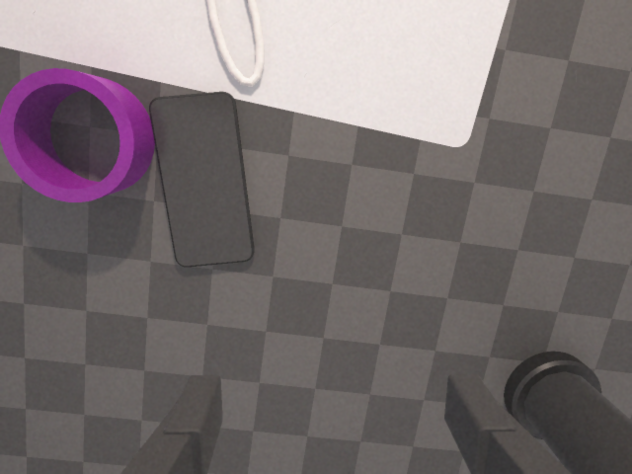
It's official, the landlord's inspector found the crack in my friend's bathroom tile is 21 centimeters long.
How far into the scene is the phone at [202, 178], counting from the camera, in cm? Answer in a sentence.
The z-distance from the camera to the phone at [202, 178] is 36.6 centimeters.
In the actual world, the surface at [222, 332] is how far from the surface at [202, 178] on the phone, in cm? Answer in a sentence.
From the surface at [202, 178] on the phone to the surface at [222, 332] it is 14.8 centimeters.
